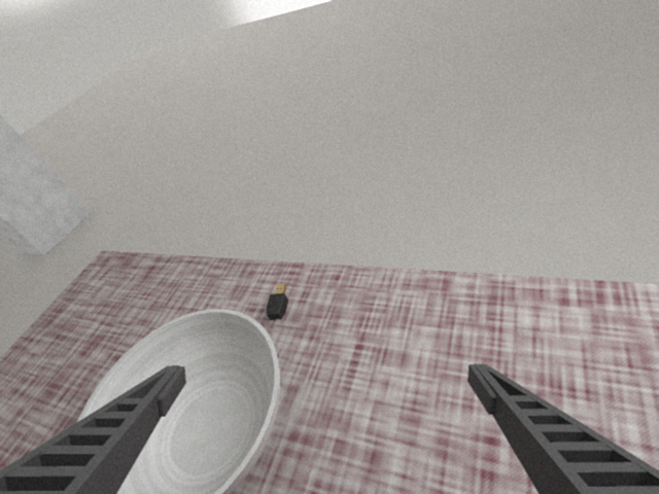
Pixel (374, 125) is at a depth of 188.9 cm.
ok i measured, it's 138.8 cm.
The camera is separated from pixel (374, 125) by 138.8 cm.
